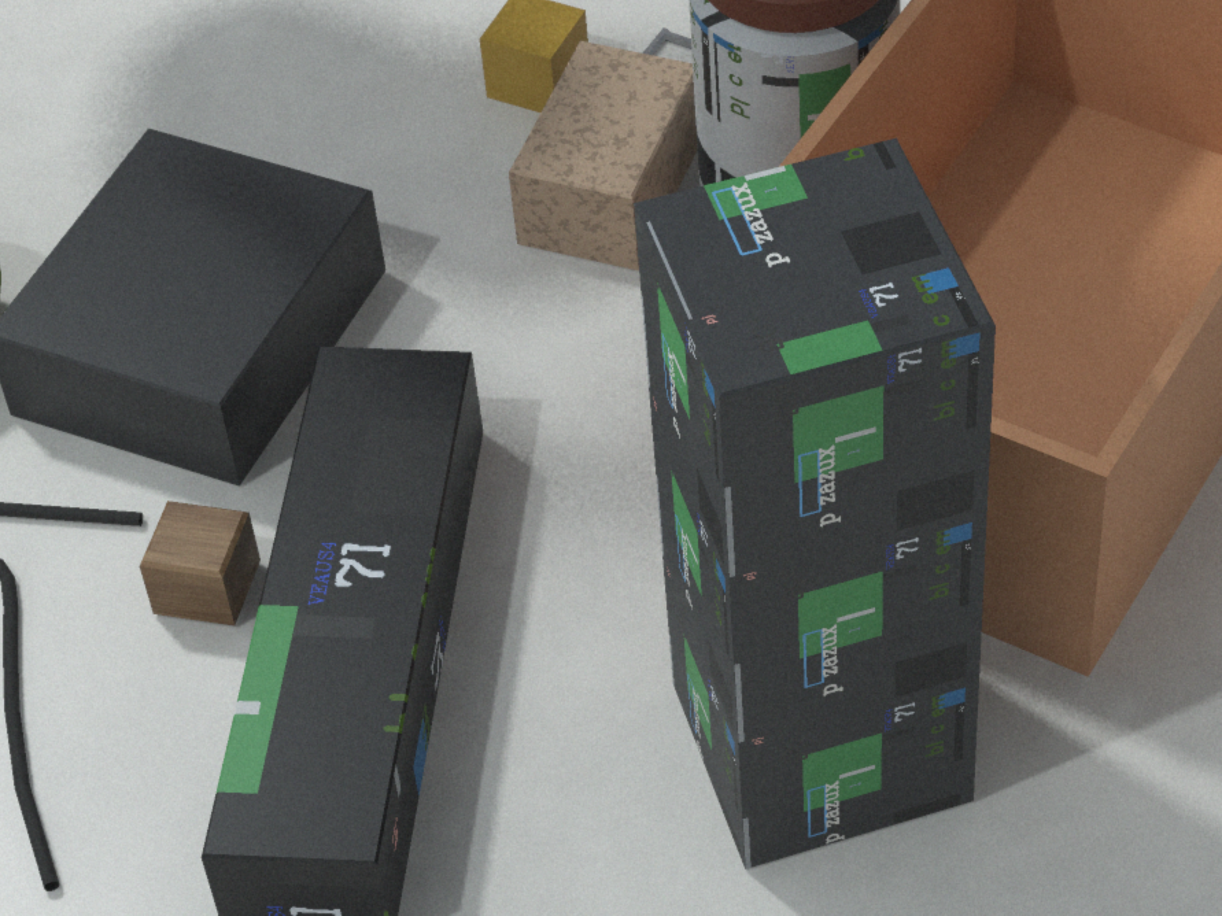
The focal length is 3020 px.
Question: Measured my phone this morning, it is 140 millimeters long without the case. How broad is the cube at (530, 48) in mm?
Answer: 30 millimeters.

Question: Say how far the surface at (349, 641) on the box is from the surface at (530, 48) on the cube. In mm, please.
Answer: 257 millimeters.

